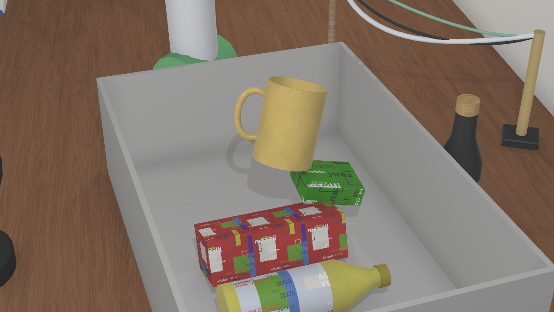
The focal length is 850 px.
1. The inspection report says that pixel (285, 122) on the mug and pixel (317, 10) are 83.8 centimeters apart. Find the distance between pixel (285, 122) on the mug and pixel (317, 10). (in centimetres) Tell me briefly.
83.8 centimeters
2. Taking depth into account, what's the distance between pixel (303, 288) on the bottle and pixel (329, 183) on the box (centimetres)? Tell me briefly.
It comes to 19.3 centimeters.
